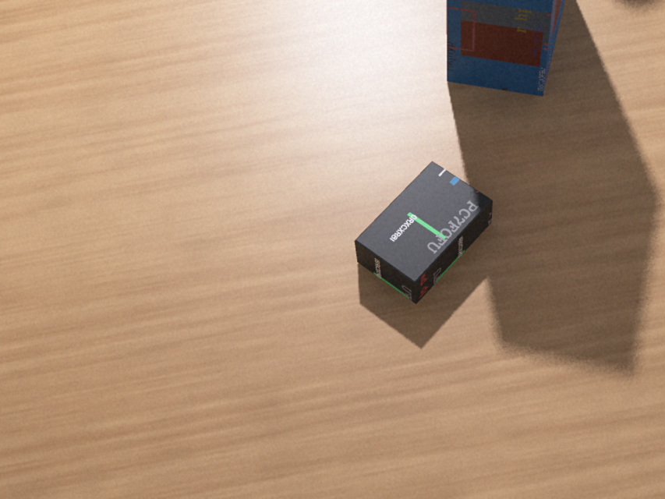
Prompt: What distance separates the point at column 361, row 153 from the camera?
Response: 752 mm

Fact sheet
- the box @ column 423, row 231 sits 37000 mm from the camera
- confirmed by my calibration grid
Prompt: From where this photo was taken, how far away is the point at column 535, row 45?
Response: 722 mm

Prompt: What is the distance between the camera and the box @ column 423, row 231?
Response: Roughly 687 mm. The 37000 mm figure must have the wrong number or unit.

